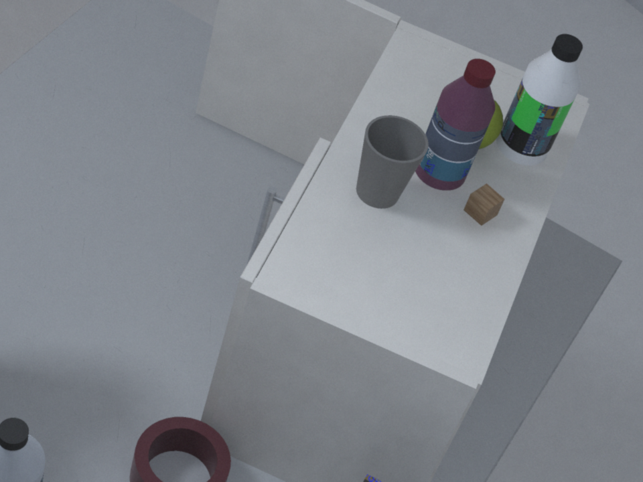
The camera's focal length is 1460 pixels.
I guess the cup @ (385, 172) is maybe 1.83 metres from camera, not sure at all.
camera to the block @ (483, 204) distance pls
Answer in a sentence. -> Relative to the camera, the block @ (483, 204) sits at a depth of 1.55 metres.
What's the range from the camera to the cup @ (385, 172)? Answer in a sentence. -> The distance between the lens and the cup @ (385, 172) is 1.5 metres.
